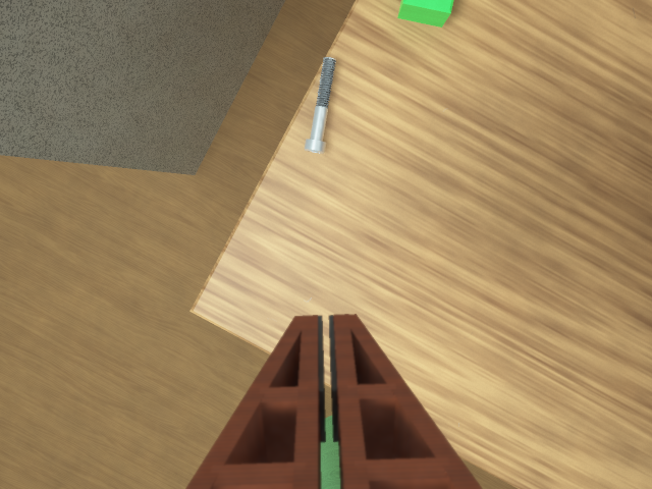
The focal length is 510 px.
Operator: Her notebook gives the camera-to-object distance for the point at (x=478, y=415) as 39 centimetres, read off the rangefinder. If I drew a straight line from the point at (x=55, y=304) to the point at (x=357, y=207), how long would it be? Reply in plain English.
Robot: 128 centimetres
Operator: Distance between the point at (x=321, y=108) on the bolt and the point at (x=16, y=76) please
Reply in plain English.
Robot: 36.6 centimetres
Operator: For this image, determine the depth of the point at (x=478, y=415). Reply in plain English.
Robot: It's 39 centimetres away.
